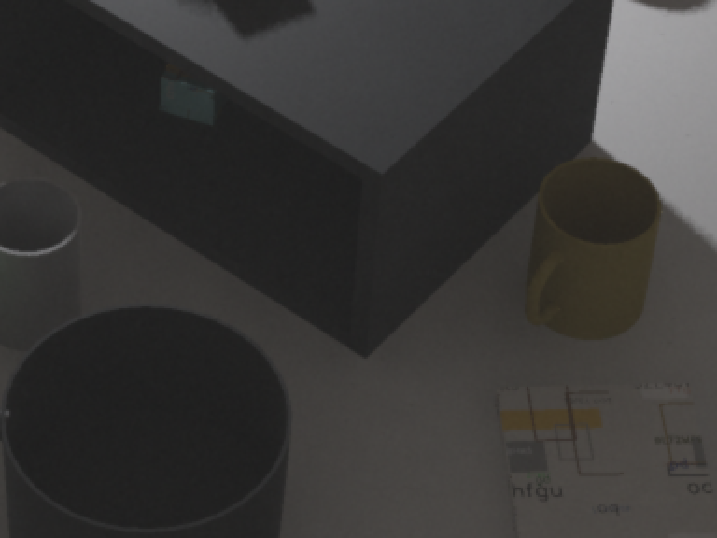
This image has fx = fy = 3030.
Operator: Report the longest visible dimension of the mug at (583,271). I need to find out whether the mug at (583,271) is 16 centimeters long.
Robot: ~14 centimeters
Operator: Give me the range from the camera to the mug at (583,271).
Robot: ~224 centimeters
